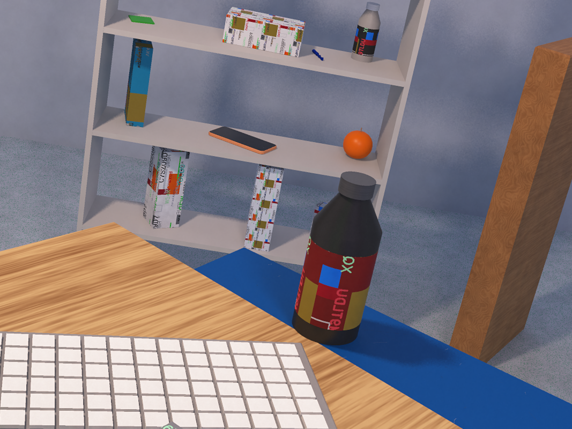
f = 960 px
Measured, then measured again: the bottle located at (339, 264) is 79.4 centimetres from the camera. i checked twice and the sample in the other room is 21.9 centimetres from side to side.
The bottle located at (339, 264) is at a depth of 79.4 centimetres.
